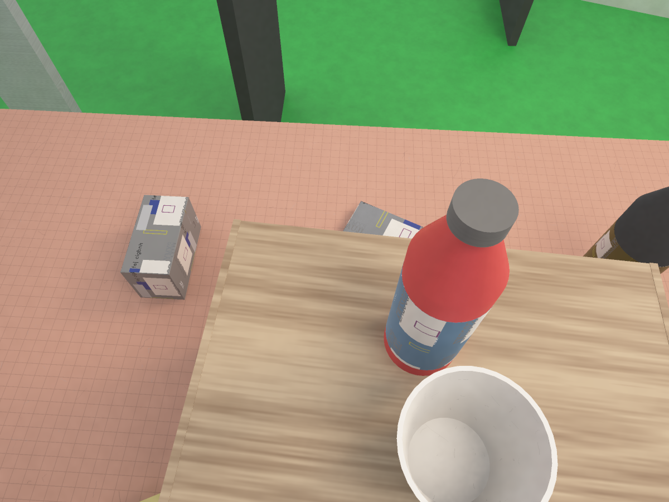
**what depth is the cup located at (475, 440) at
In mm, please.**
about 335 millimetres

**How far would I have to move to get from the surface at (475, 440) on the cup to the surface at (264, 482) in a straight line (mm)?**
about 148 millimetres

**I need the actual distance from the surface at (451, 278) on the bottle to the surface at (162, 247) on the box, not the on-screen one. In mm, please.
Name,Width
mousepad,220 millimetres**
about 477 millimetres

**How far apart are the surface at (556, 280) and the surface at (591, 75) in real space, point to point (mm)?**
about 2166 millimetres

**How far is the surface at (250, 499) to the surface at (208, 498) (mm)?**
about 28 millimetres

